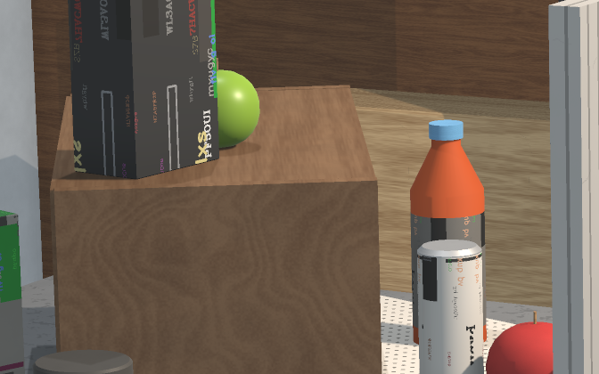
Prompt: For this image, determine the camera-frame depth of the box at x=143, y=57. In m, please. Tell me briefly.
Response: Close to 2.79 meters.

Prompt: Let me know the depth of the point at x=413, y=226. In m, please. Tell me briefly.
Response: Around 3.19 meters.

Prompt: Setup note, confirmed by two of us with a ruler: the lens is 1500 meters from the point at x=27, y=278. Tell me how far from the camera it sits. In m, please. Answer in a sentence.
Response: Roughly 6.61 meters. The 1500 meters figure must have the wrong number or unit.

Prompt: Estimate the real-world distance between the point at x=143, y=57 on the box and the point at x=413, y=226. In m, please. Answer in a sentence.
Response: My estimate is 0.48 meters.

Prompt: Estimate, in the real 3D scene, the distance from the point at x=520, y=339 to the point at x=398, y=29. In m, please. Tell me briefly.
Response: Roughly 3.15 meters.

